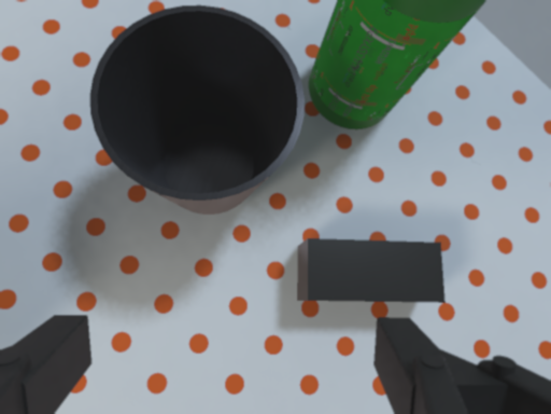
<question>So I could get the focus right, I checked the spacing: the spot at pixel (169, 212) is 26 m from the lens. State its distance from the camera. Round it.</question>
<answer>About 26 centimeters, going by the photo. Is 26 m a typo?</answer>
